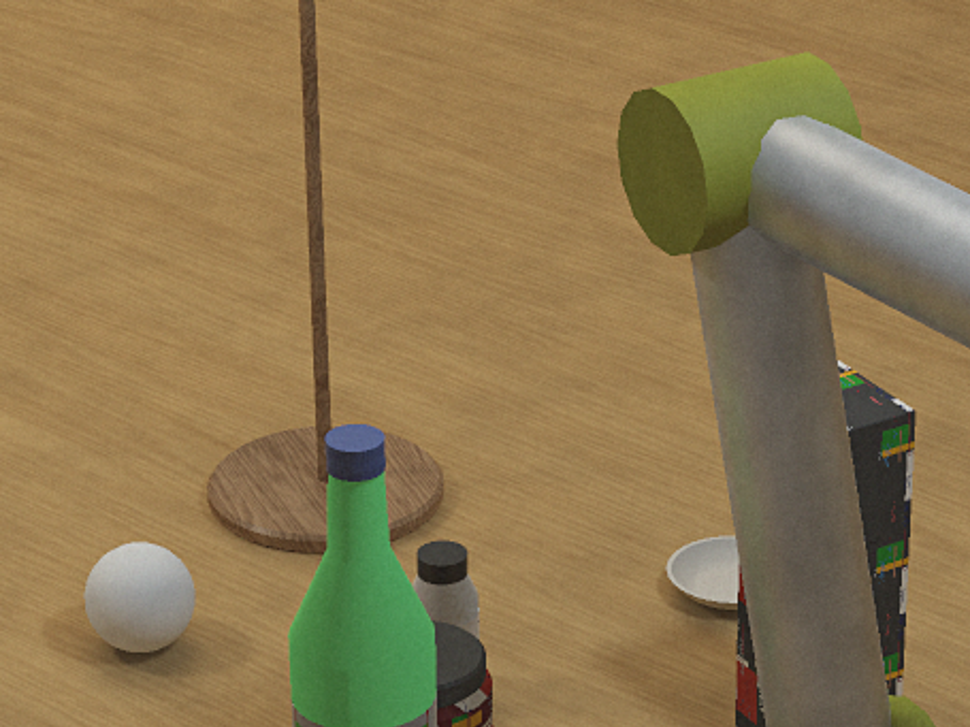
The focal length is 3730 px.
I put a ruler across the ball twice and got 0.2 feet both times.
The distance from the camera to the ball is 6.9 feet.
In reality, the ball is 0.2 feet wide.
